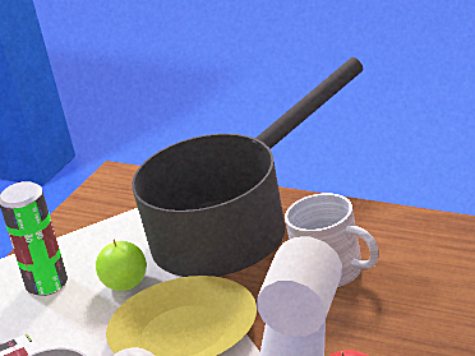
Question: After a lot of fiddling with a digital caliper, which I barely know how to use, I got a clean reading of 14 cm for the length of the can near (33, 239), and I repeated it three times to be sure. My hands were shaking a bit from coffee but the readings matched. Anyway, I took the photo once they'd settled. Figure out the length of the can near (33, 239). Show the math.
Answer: True span = 14.0 cm (from the question)
There's nothing to calculate: the length is 14.0 cm.
